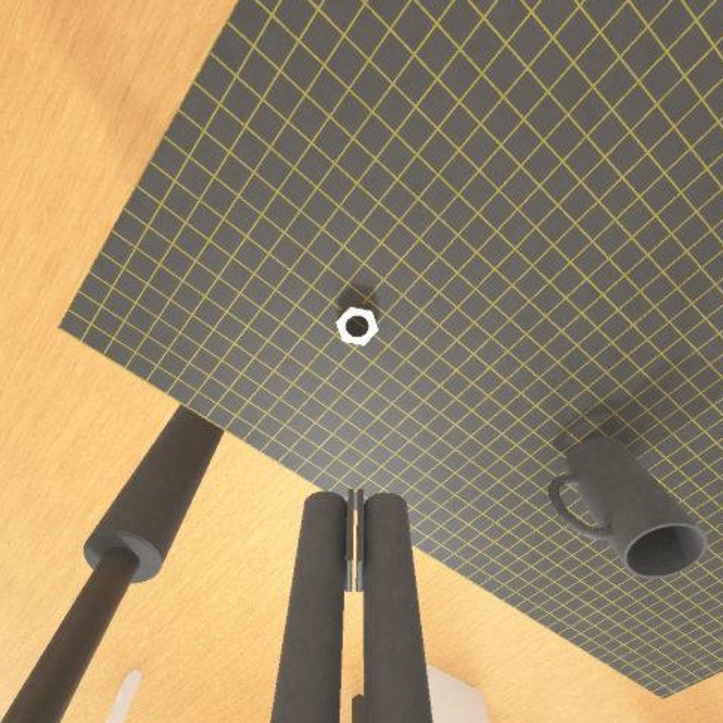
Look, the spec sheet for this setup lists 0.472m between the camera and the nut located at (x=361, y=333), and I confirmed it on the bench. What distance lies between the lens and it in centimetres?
47.2

